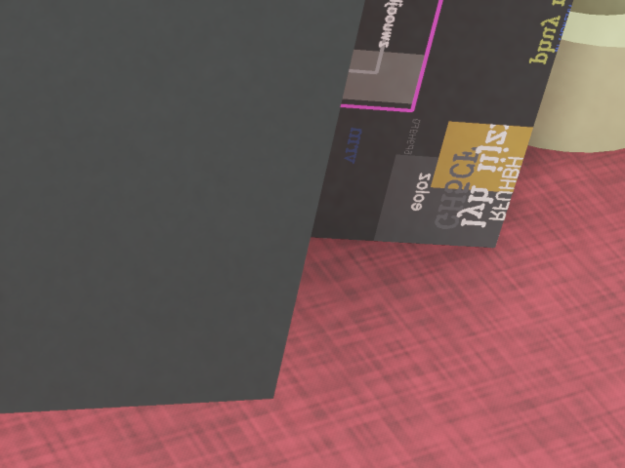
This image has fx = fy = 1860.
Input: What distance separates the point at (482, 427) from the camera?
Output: ~22.6 inches
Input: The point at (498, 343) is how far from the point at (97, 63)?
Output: ~10.3 inches
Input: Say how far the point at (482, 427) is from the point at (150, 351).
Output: ~6.7 inches
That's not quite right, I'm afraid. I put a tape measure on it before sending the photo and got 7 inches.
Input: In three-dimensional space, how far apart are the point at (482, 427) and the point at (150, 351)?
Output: 7 inches
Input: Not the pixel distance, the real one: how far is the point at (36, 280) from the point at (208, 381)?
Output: ~2.3 inches
